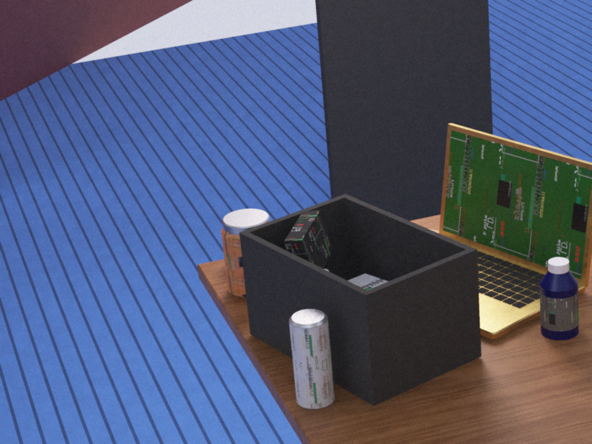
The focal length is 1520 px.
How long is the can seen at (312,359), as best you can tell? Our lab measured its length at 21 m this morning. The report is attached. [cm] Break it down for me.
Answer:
21 m can't be right, so I'll go by the picture.
Distance from the camera ≈ 208.0 cm
Edges: (307, 309), (316, 410)
Span in pixels = √((316 - 307)² + (410 - 309)²) = 101 px
Physical span = distance from the camera · span in pixels / focal length = 208.0 · 101 / 1520 = 13.8 cm
